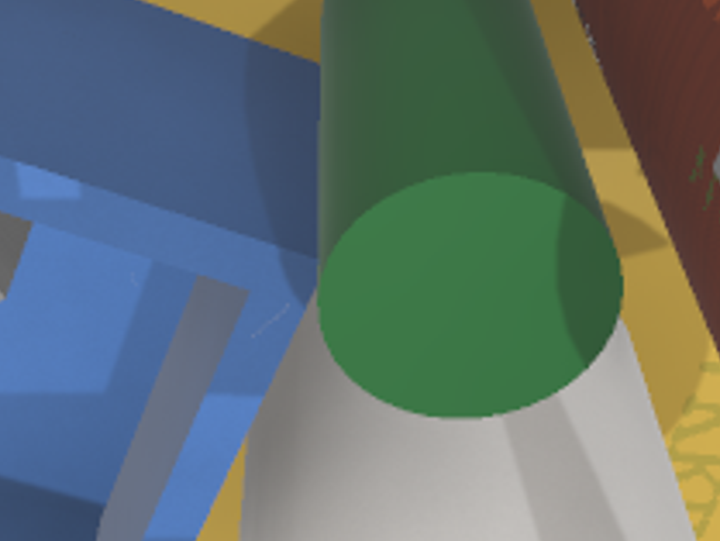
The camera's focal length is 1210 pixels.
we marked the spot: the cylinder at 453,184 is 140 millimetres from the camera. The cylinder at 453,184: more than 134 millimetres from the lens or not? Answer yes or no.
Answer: Yes.
